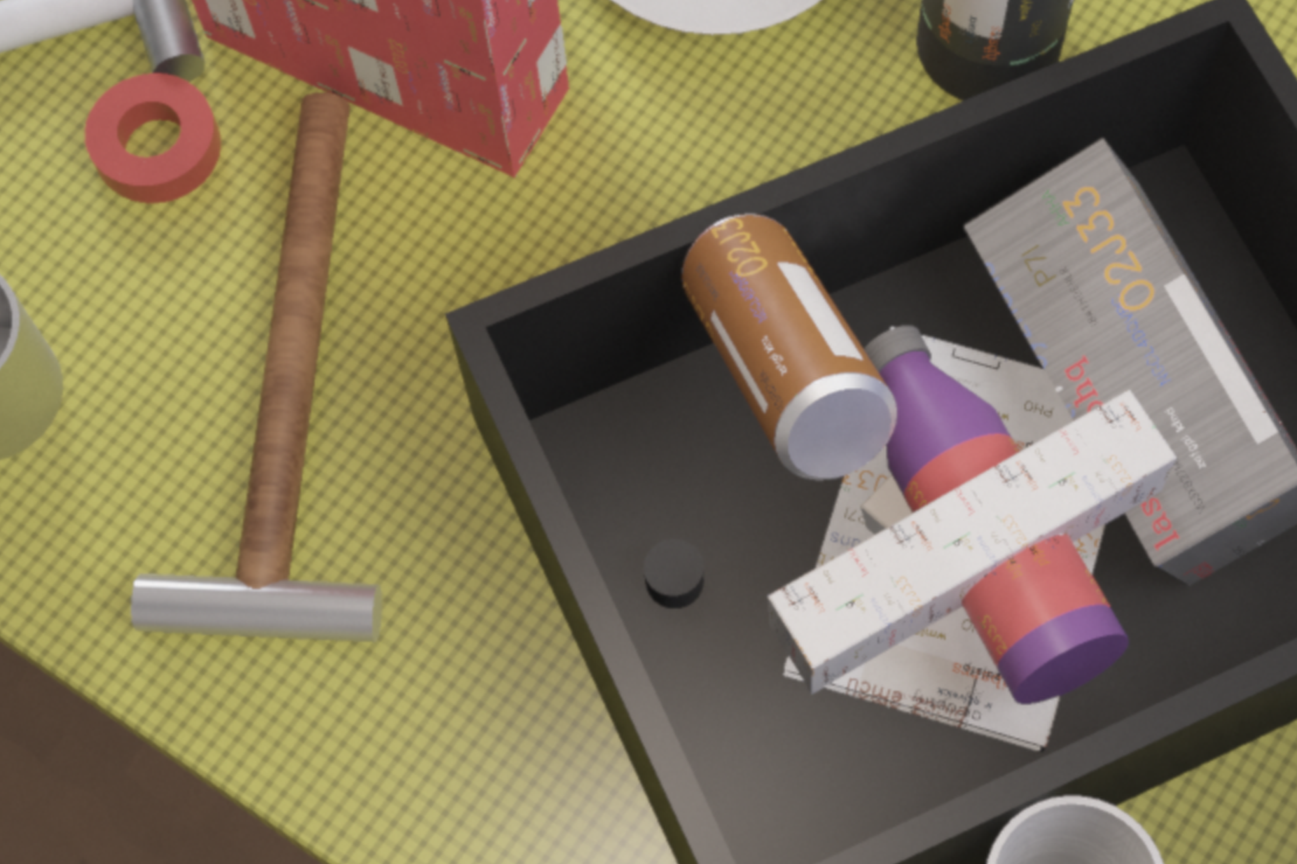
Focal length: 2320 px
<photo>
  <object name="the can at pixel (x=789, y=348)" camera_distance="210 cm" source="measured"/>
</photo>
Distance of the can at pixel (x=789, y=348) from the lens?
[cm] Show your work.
Distance from the camera: about 210.0 cm (given)
So the depth is 210.0 cm.
